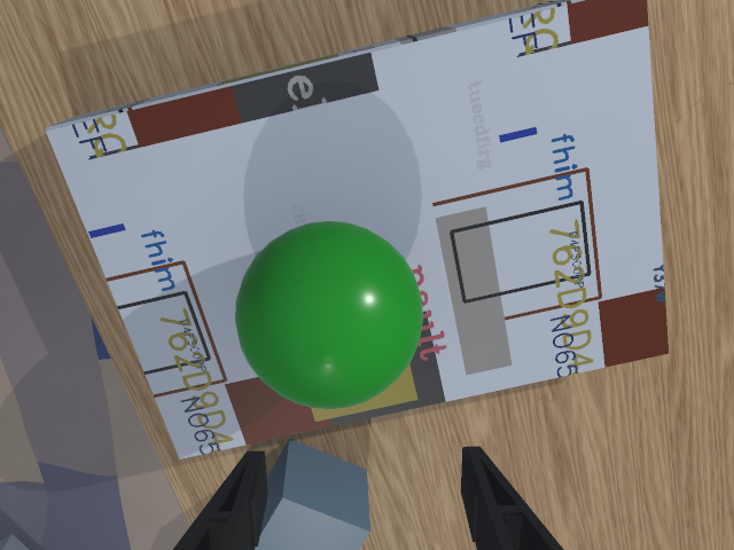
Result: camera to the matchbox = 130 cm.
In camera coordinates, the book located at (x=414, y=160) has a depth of 23 cm.
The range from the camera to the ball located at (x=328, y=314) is 19 cm.
